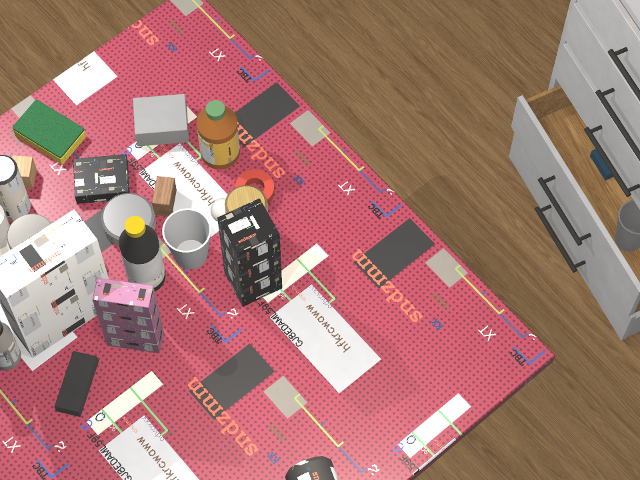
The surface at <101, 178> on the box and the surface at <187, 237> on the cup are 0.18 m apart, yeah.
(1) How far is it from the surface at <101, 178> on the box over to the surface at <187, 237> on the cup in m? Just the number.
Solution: 0.18
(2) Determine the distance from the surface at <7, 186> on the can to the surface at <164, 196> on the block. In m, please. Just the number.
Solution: 0.26
